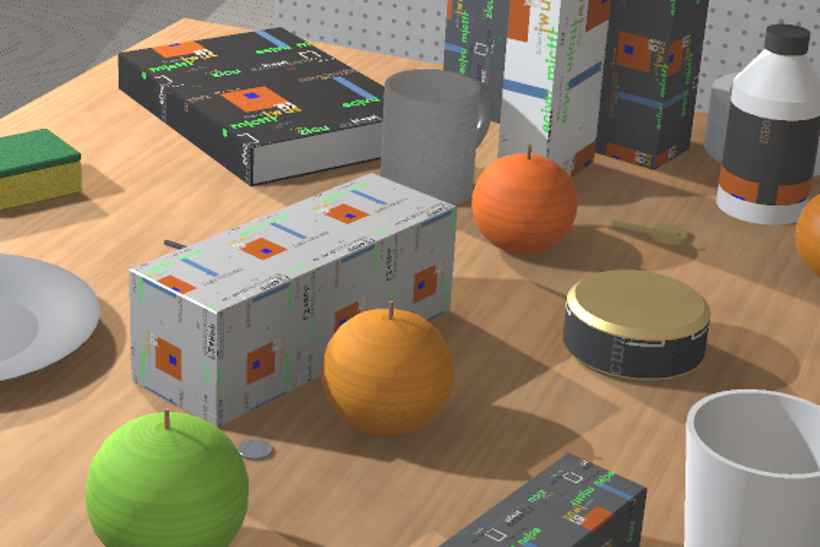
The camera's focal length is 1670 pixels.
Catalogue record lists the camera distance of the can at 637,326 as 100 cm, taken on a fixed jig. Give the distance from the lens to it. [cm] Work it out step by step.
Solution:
Depth = 100.0 cm (as stated)
So the depth is 100.0 cm.
